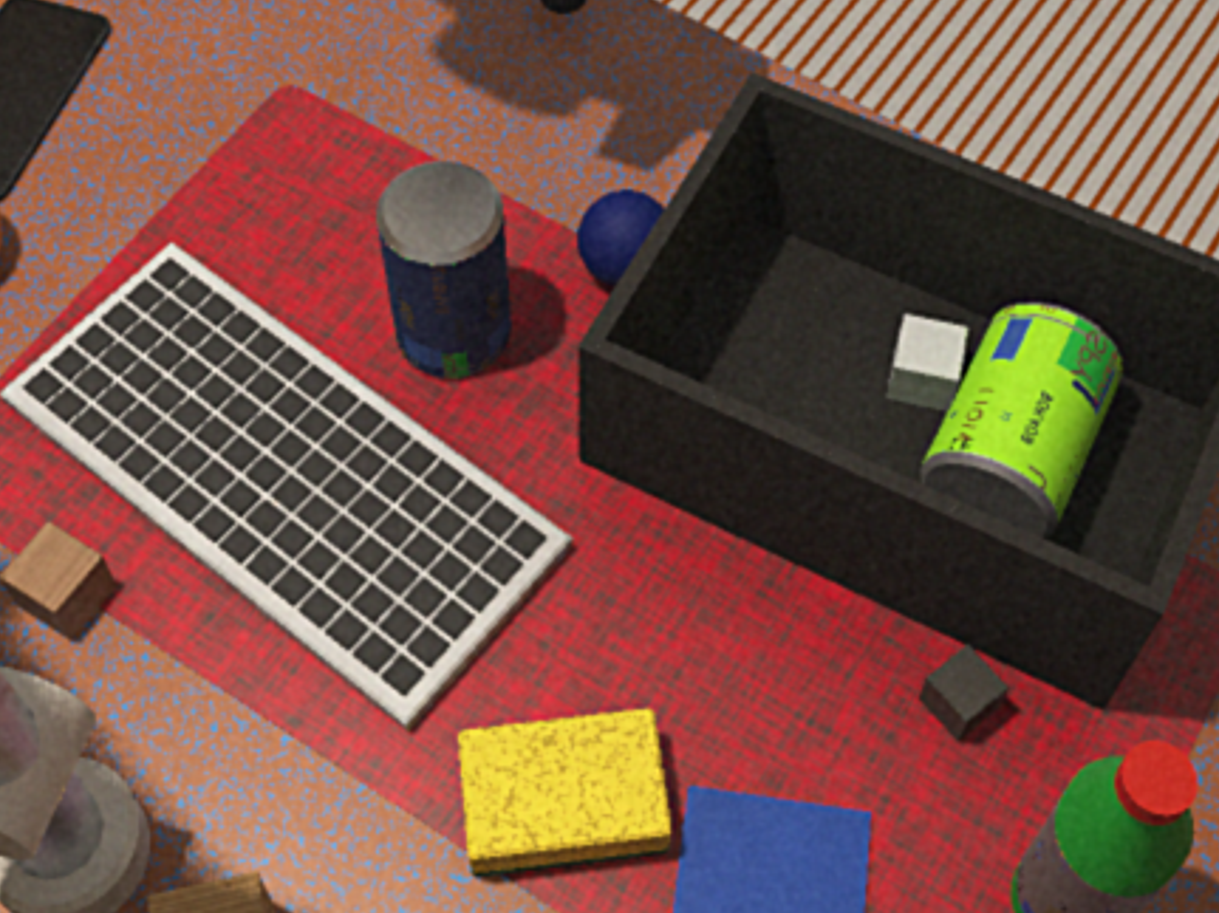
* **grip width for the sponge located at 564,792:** 6.5 cm
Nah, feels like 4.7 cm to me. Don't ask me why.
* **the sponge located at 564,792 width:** 6.5 cm
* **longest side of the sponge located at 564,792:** 9.3 cm
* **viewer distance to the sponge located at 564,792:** 87.6 cm
